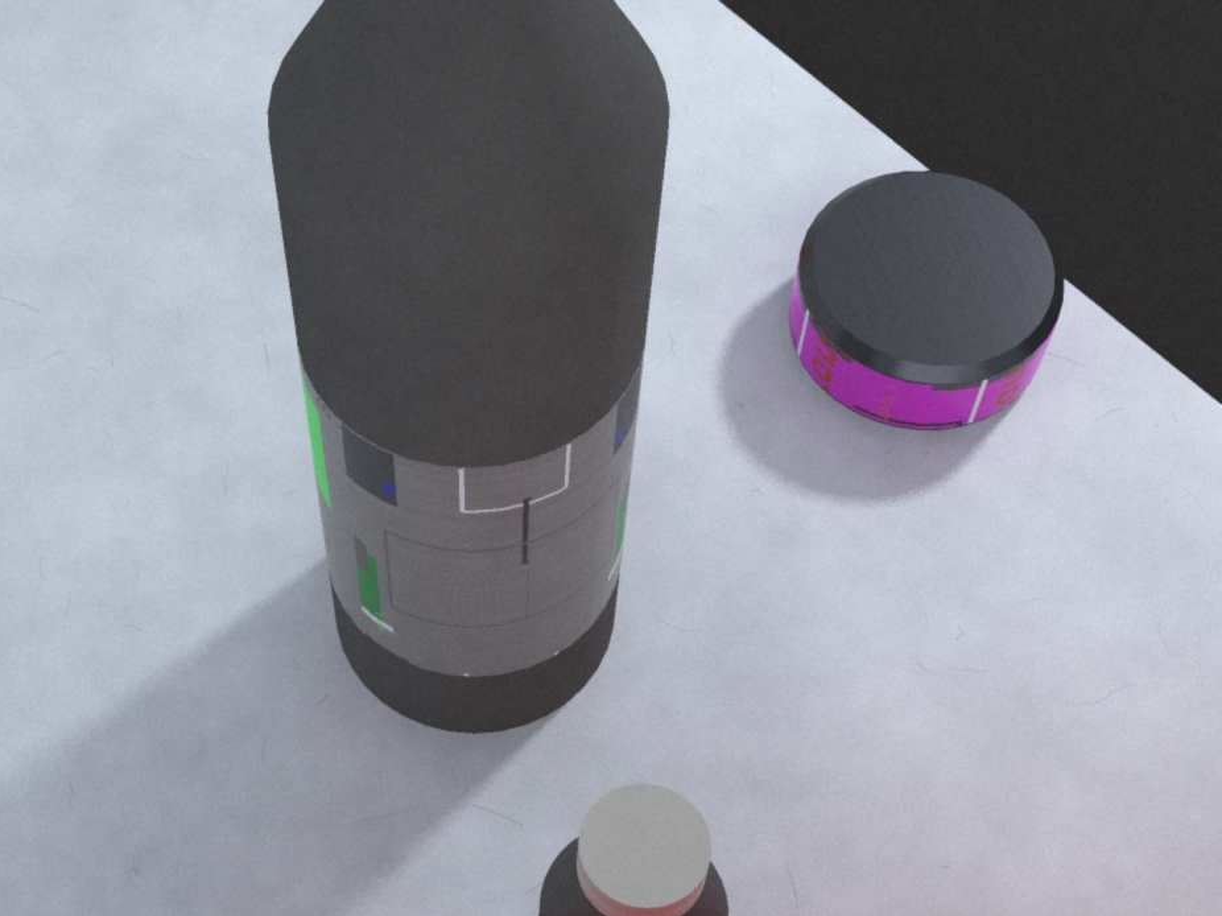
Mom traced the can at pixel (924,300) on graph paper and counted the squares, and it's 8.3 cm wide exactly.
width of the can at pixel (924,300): 8.3 cm.
